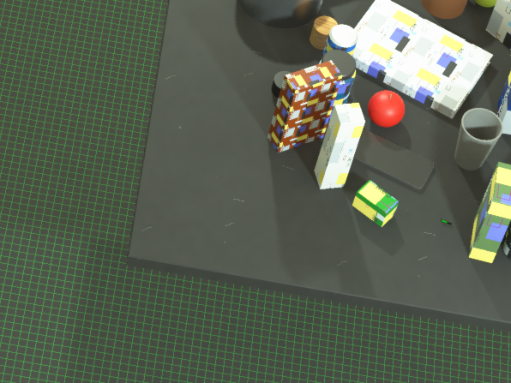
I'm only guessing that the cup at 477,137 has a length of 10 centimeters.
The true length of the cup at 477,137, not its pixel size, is 11 centimeters.
